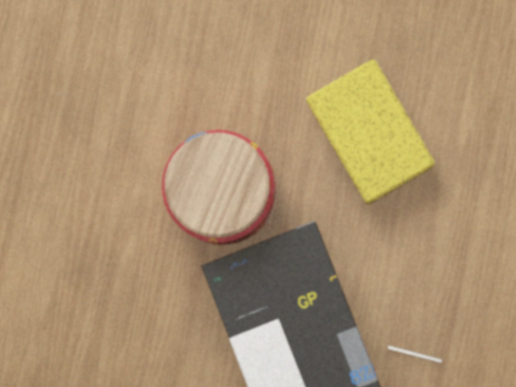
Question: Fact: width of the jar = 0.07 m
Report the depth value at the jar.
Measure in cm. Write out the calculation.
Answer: Actual size = 7.0 cm, as given
Opposite edges: (162, 187), (276, 187)
Size in the image = 276 − 162 = 114 px
Focal length ≈ 3750 px
Depth = focal length × actual size / size in the image = 3750 × 7.0 / 114 = 230.3 cm
